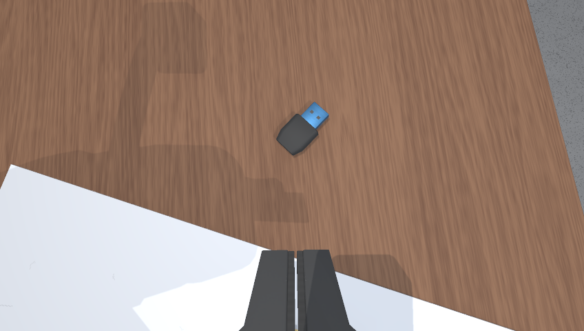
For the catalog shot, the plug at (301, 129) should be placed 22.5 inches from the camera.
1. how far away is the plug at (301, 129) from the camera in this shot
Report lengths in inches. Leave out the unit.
5.9
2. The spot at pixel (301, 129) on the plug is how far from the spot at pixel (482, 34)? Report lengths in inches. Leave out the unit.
4.9
